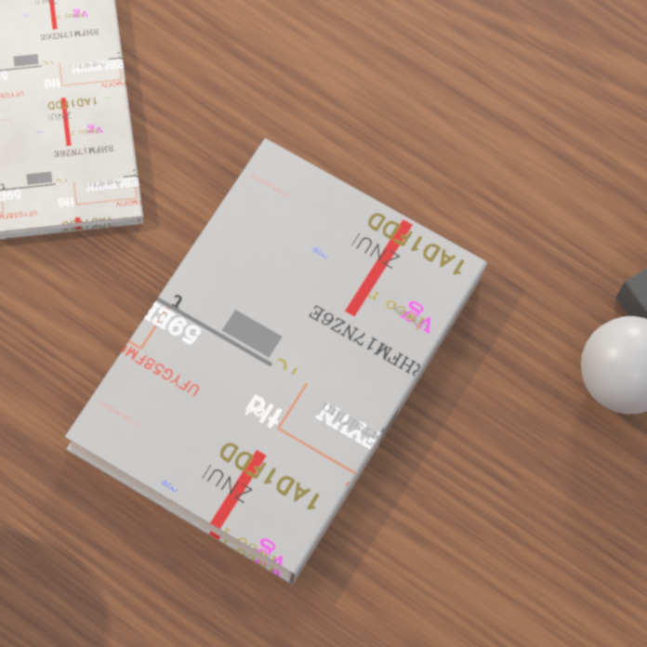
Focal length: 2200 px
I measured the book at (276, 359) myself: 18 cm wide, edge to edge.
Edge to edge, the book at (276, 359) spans 18 cm.
